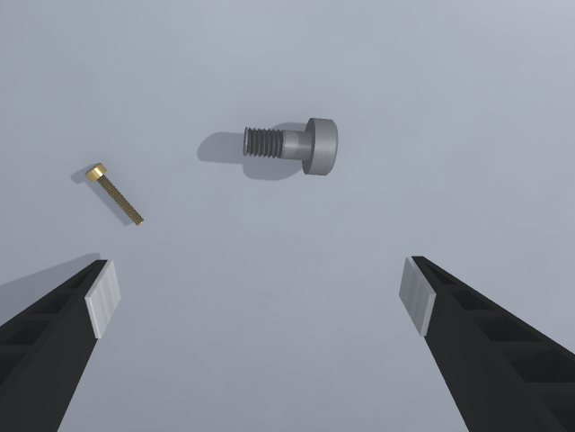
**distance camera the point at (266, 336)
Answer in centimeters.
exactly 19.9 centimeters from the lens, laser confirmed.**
19.9

